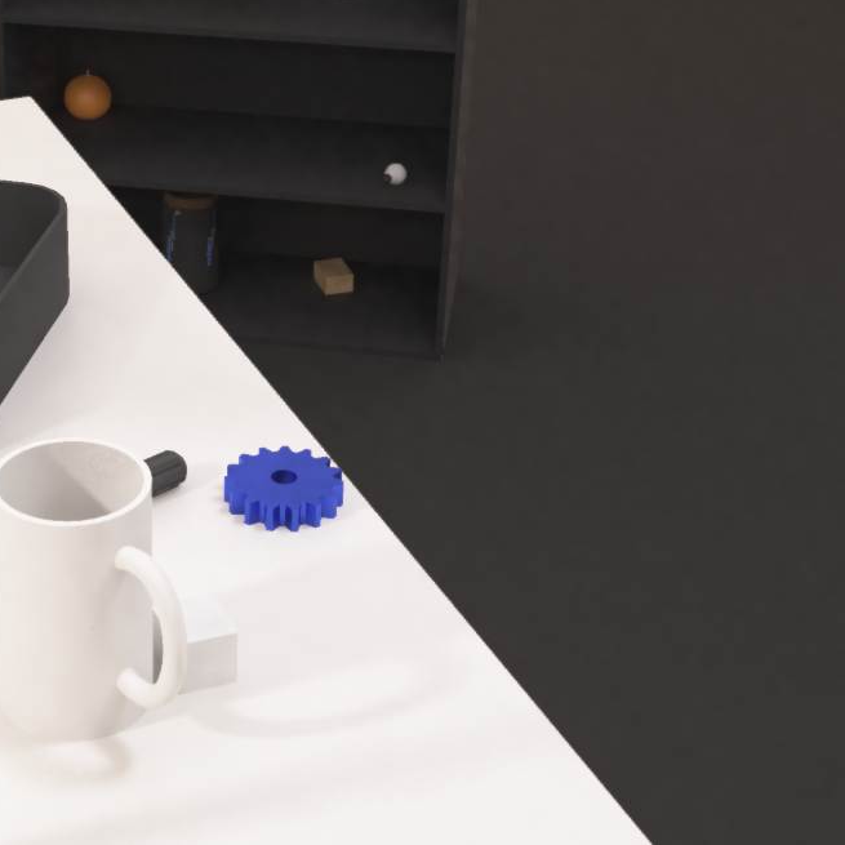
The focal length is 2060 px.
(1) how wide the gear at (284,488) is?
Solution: 0.059 meters.
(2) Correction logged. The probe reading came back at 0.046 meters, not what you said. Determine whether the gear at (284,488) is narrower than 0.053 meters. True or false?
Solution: True.
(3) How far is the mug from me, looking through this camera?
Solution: 0.654 meters.
